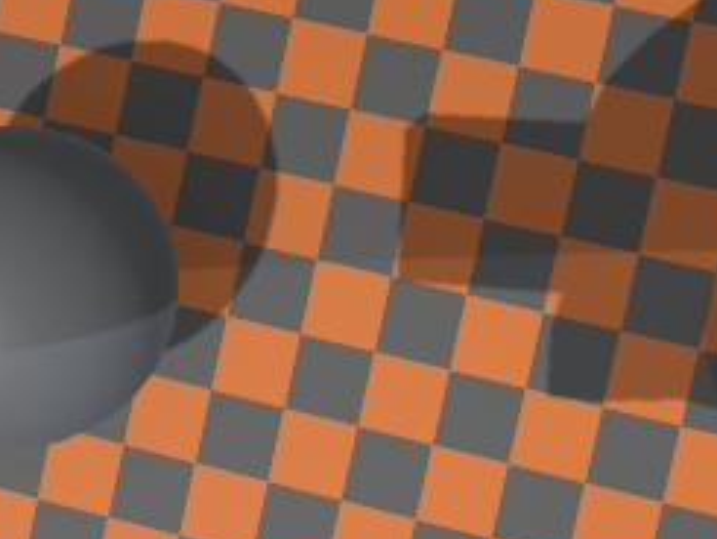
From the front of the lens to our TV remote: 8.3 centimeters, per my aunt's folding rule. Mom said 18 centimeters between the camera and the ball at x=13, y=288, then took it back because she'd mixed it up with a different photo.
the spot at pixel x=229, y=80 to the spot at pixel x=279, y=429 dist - 4.8 centimeters
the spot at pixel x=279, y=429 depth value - 18.8 centimeters
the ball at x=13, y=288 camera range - 15.1 centimeters
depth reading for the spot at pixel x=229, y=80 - 18.6 centimeters
